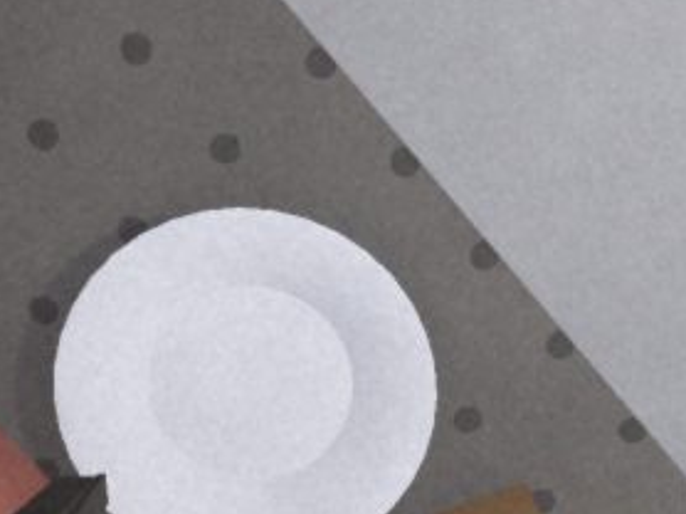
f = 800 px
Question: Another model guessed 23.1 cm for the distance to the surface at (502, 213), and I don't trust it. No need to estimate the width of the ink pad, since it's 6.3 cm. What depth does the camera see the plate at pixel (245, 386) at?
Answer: Somewhere near 30.7 cm.

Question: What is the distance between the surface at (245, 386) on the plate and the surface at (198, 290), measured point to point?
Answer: 4.2 cm or so.

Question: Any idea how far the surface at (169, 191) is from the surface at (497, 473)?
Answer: Estimated: 16.8 cm.

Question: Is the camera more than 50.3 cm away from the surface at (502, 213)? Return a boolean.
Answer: True

